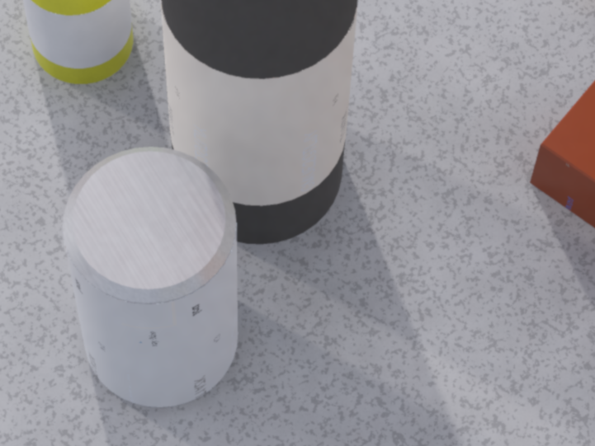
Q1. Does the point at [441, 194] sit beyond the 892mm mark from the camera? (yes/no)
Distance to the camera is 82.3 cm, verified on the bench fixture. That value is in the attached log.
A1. No.

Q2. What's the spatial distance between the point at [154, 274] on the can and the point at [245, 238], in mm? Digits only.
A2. 123

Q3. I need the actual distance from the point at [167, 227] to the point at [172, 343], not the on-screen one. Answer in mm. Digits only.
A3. 48

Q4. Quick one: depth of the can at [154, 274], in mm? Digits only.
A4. 689

